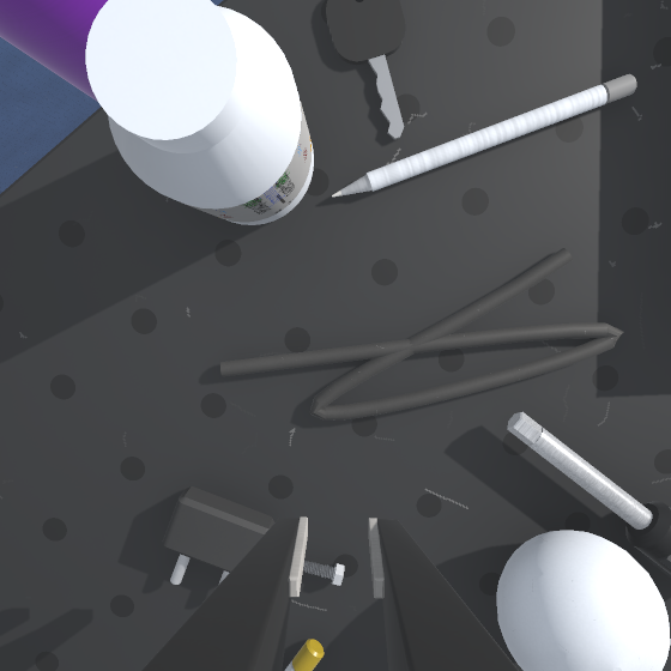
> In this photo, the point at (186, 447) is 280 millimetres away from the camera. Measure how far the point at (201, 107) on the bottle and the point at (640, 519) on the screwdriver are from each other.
263 millimetres
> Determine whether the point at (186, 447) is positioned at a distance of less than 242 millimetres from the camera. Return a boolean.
false
